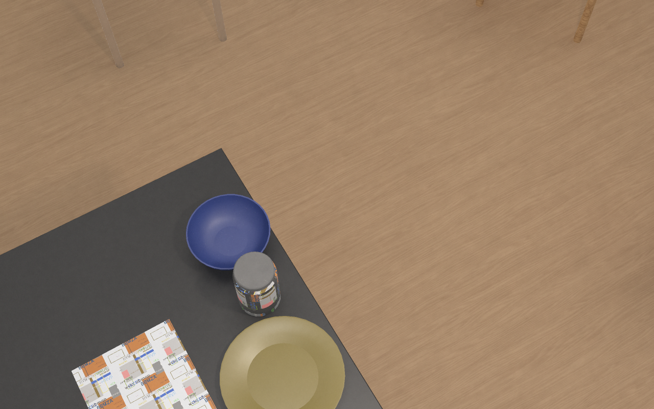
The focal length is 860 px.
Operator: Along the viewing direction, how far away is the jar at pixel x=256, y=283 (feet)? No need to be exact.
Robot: About 5 feet.
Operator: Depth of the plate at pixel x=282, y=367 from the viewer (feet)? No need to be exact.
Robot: About 5 feet.
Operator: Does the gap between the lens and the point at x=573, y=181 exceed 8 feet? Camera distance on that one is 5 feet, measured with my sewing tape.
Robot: Nope.
